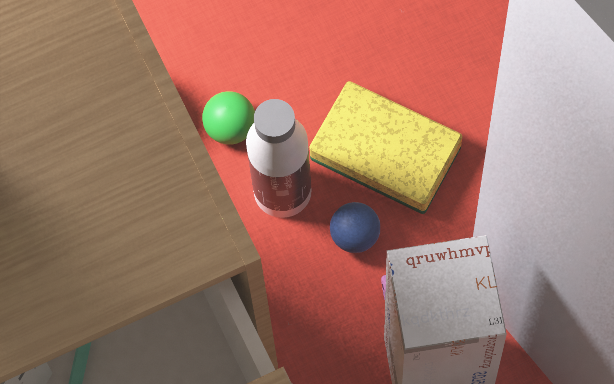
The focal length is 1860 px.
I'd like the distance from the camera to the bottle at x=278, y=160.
54.3 inches
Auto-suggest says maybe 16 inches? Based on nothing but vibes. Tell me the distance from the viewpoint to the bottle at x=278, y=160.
54.3 inches
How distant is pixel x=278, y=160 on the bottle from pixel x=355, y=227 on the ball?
3.8 inches
